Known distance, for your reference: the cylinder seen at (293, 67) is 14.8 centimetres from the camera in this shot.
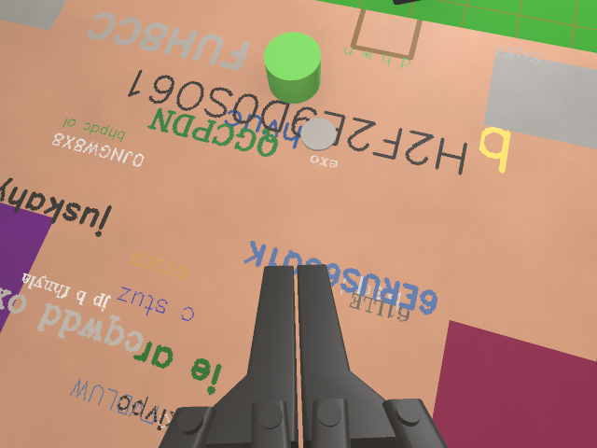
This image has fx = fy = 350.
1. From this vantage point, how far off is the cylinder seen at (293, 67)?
It's 14.8 centimetres away.
